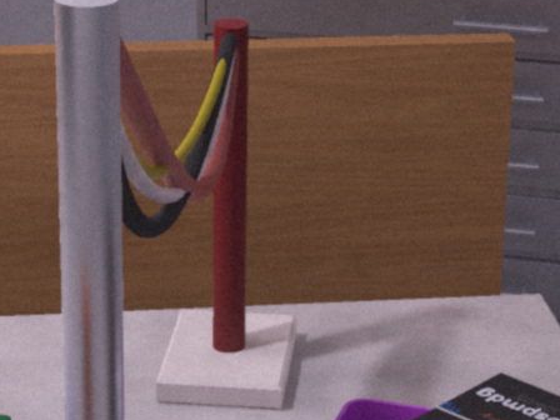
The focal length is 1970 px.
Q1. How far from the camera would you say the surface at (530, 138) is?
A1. around 269.2 centimetres

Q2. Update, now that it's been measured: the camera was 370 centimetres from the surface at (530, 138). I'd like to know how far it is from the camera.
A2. 370 centimetres

